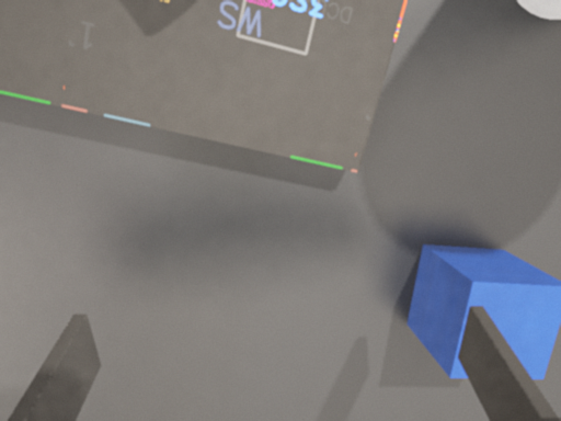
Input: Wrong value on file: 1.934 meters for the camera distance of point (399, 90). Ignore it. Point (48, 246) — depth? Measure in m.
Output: 0.15
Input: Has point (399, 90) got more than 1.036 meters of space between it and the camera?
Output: no
